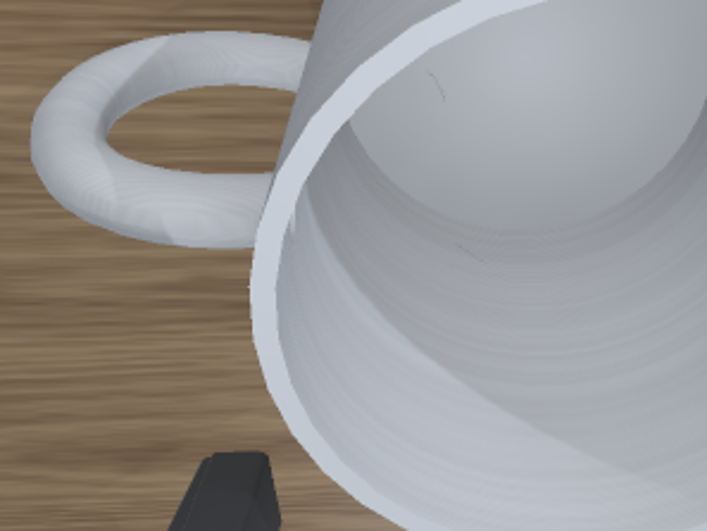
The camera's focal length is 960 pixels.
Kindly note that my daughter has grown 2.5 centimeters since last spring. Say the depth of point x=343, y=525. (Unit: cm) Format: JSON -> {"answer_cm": 27.9}
